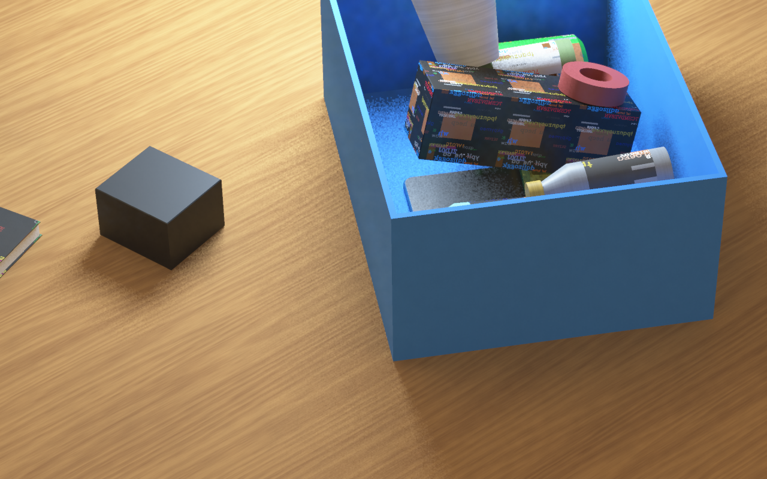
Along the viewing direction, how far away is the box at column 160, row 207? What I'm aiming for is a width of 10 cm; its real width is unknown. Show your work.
Physical size ≈ 11.6 cm
Endpoints: (106, 179), (214, 234)
Size in the image = √((214 - 106)² + (234 - 179)²) = 121 px
Focal length ≈ 2480 px
Depth = focal length × physical size / size in the image = 2480 × 11.6 / 121 = 237.8 cm
